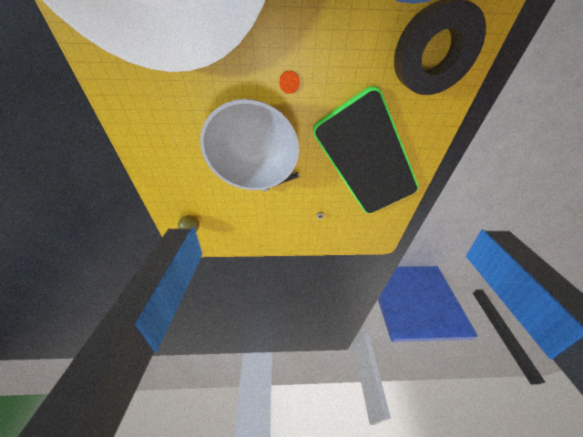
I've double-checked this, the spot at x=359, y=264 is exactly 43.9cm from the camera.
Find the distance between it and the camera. 43.9cm
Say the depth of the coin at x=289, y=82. 22cm
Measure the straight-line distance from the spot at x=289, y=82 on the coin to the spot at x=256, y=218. 18.5cm
